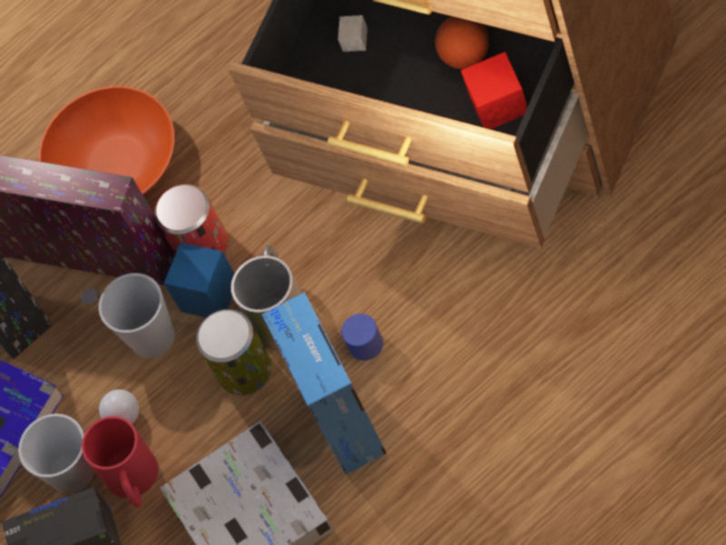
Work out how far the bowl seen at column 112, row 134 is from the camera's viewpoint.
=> Approximately 373 centimeters.
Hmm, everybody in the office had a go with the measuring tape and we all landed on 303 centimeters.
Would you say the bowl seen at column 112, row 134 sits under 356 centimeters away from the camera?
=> Yes
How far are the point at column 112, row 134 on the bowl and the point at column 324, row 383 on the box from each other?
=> It comes to 53 centimeters.
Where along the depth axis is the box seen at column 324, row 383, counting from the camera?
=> That's 264 centimeters.
